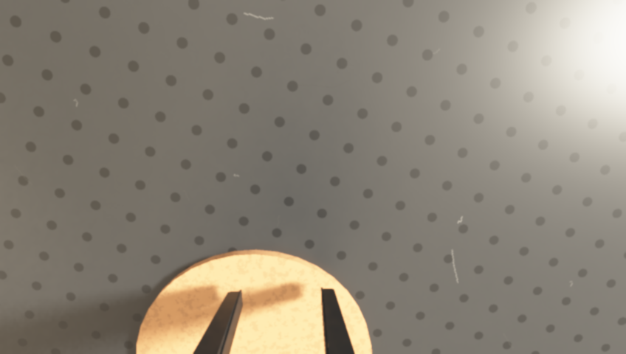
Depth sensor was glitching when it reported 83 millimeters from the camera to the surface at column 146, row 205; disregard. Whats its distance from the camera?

134 millimeters.

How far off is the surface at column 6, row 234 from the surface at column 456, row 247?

163 millimeters.

